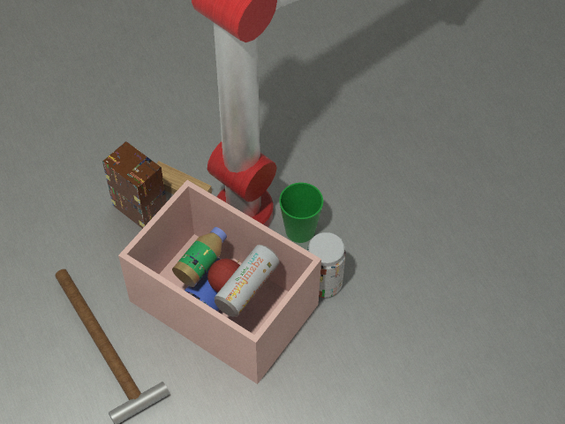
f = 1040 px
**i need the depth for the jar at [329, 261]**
188 centimetres

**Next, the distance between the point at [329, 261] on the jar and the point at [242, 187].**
21 centimetres

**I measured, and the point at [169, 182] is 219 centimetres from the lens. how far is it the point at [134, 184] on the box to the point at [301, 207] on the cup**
35 centimetres

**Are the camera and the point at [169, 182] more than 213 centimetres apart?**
yes

